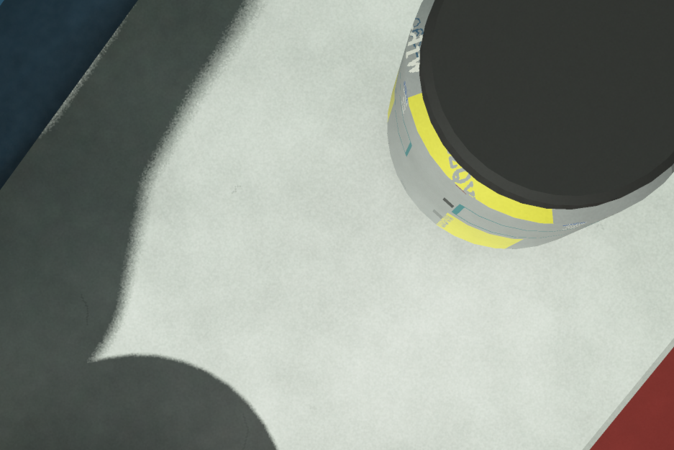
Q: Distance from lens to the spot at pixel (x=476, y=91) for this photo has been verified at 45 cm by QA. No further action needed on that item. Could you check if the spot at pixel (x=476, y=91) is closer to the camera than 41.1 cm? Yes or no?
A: No
